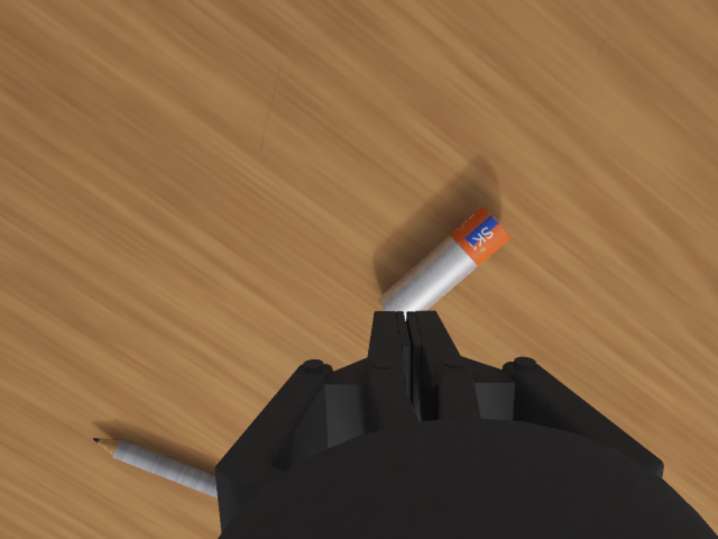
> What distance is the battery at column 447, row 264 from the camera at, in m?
The camera is 0.256 m from the battery at column 447, row 264.
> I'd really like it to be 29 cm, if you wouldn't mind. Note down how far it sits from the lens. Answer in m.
Roughly 0.256 m.
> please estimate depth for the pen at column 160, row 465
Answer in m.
The depth is 0.294 m.
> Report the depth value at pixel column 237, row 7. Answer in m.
0.249 m or so.
